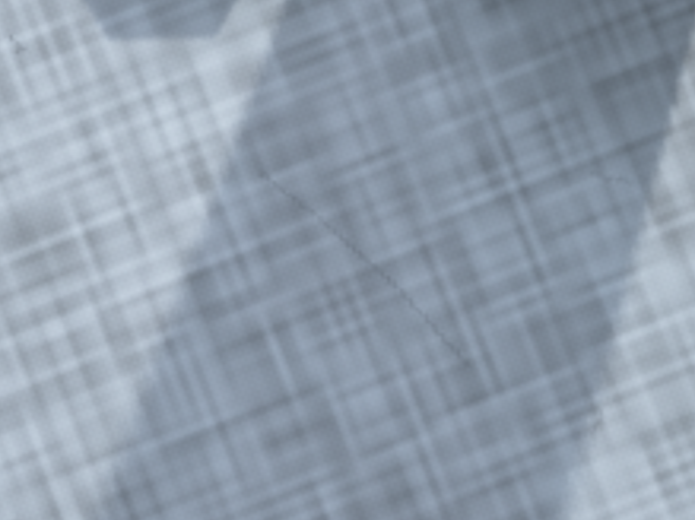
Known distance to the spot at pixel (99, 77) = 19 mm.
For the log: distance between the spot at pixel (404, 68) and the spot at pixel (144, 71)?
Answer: The distance is about 3.7 cm.
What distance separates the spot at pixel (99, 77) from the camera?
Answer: It looks closer to 19 cm, so I'd double-check that 19 mm.
